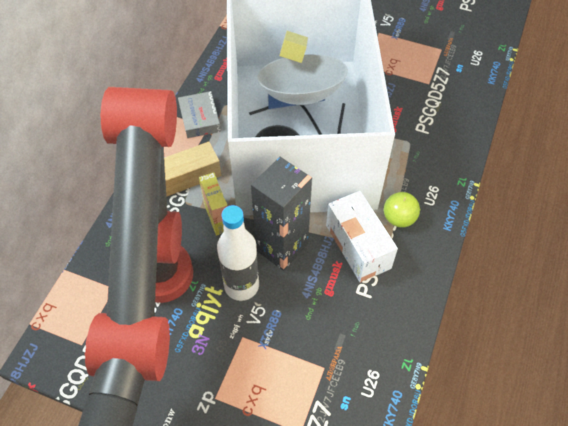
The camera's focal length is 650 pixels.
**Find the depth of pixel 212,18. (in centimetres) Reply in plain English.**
That's 215.1 cm.

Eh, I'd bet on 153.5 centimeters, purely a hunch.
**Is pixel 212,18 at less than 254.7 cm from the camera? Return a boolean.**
True

